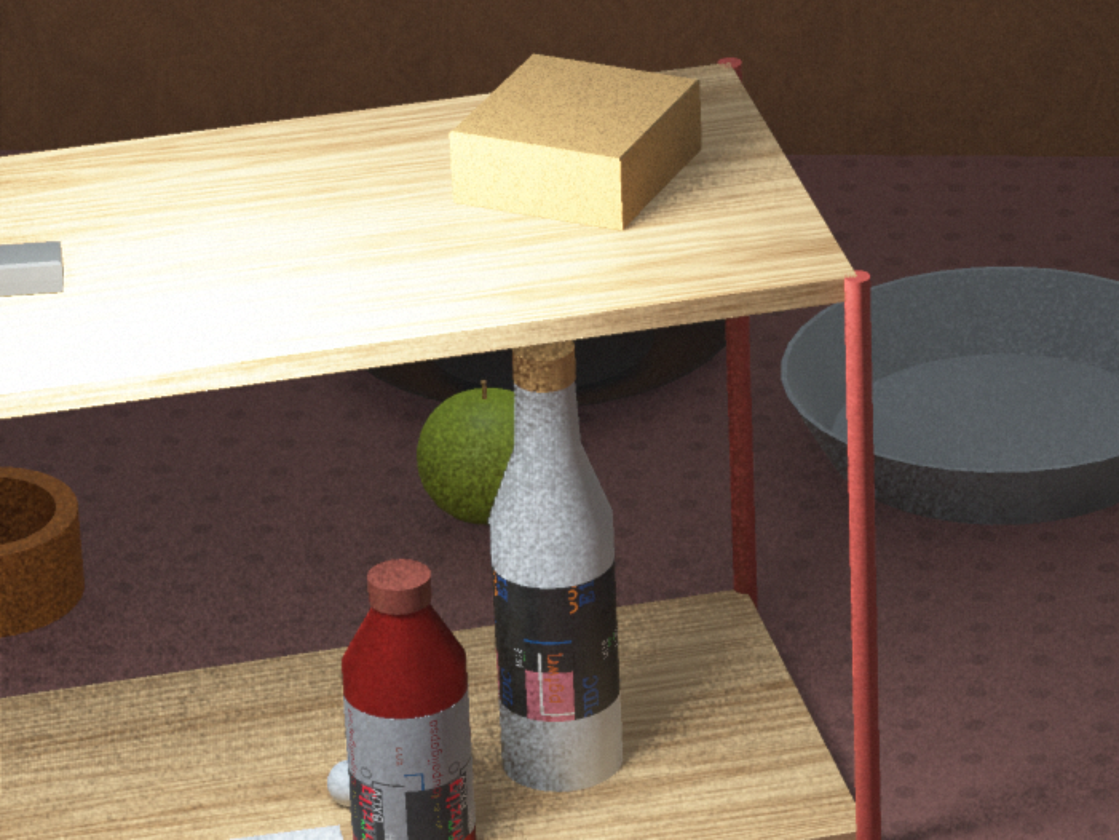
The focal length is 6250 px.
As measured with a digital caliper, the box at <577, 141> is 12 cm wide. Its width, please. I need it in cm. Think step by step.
True size ~ 12.0 cm (from the question)
No estimate is needed, so the answer is 12.0 cm.
